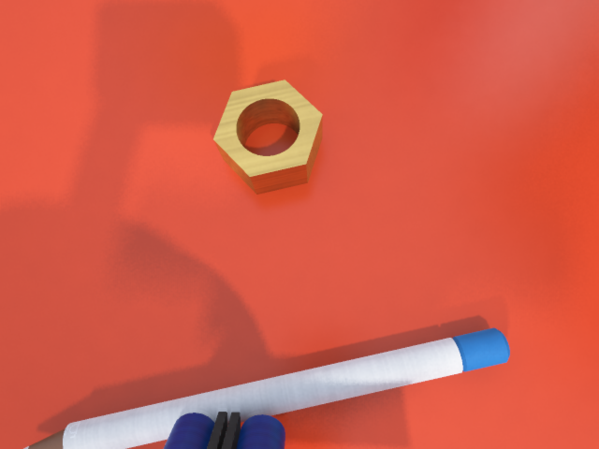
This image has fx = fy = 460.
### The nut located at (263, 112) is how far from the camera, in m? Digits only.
0.13

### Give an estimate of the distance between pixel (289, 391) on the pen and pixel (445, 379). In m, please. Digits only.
0.04

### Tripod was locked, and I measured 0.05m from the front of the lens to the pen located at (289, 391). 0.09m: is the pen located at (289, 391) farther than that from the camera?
No.

